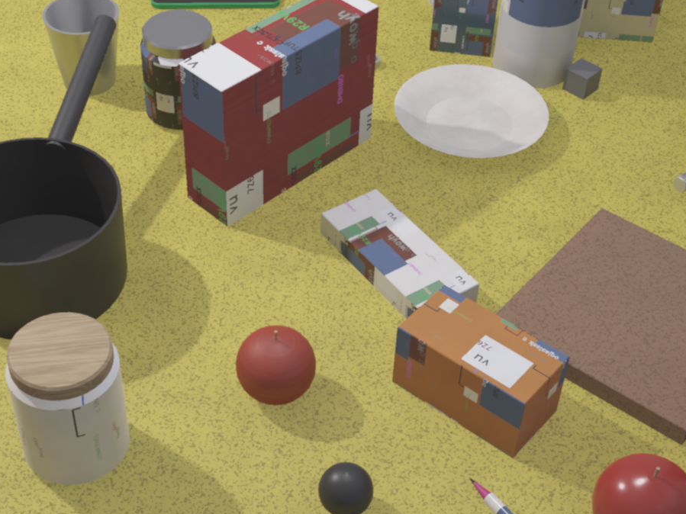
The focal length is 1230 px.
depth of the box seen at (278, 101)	44.9 inches
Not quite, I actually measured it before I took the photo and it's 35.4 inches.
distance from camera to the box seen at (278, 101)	35.4 inches
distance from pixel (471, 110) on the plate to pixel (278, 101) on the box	8.4 inches
